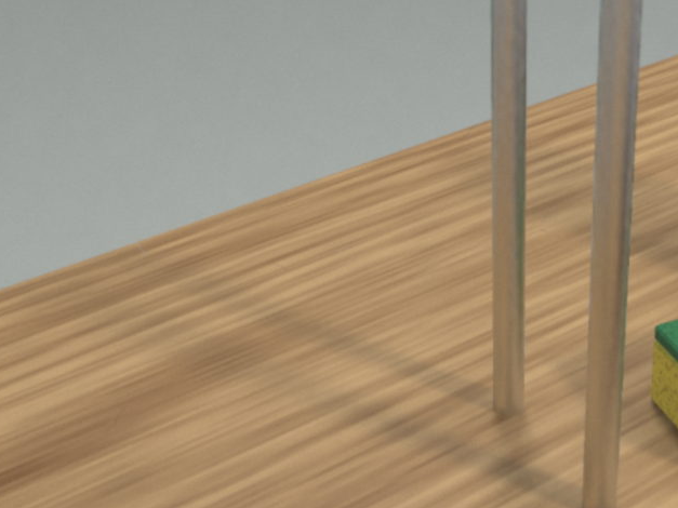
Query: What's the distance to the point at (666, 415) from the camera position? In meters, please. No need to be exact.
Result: About 0.49 metres.
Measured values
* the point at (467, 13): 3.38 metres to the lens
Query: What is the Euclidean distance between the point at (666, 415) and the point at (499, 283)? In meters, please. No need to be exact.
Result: About 0.09 metres.
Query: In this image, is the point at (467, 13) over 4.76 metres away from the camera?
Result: No.
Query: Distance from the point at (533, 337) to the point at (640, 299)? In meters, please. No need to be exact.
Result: About 0.06 metres.
